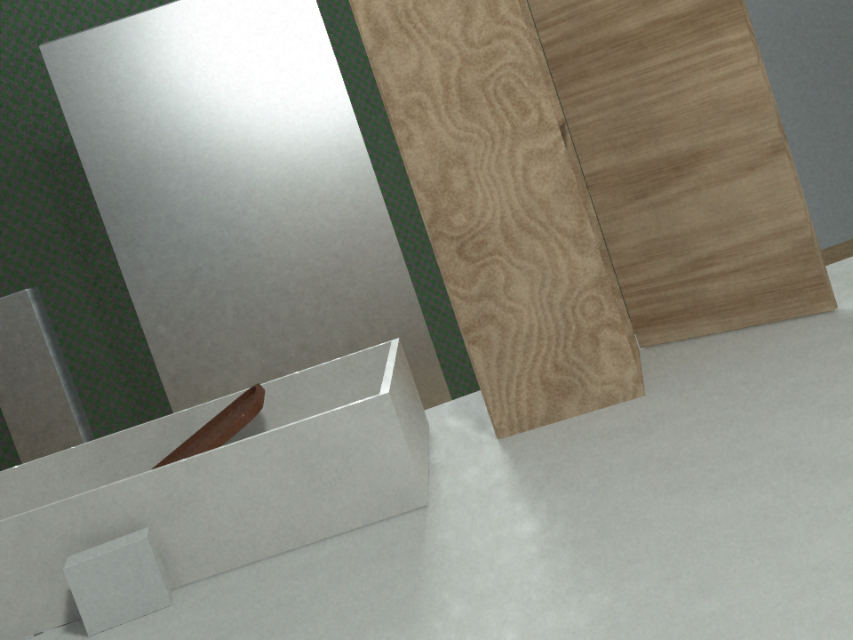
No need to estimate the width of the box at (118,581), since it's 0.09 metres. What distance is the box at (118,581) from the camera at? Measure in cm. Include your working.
Real span = 9.0 cm (as stated)
Edge pixels: (74, 598), (162, 565)
Span in the image = sqrt((162 - 74)^2 + (598 - 565)^2) = 94 px
Focal length: about 1370 px
Distance = focal length * real span / span in the image = 1370 * 9.0 / 94 = 131.2 cm
